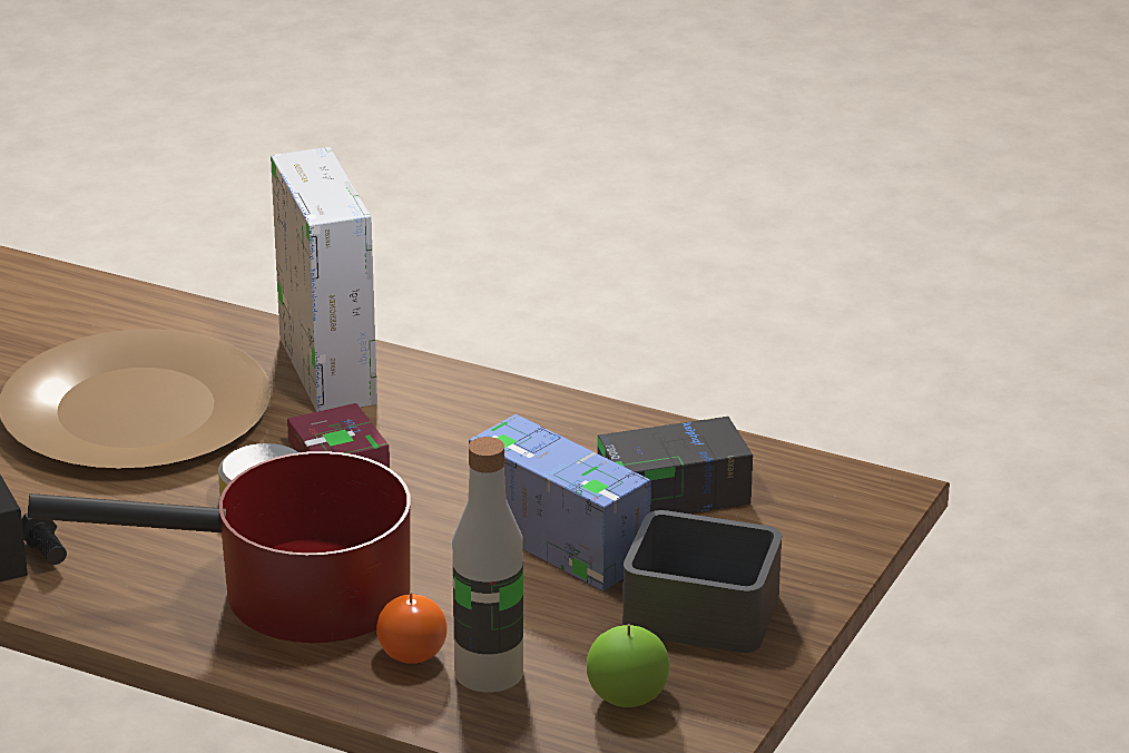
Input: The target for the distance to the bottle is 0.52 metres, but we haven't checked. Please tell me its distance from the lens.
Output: 2.68 metres
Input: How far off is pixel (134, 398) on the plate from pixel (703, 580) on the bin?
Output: 0.69 metres
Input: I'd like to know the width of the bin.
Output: 0.14 metres
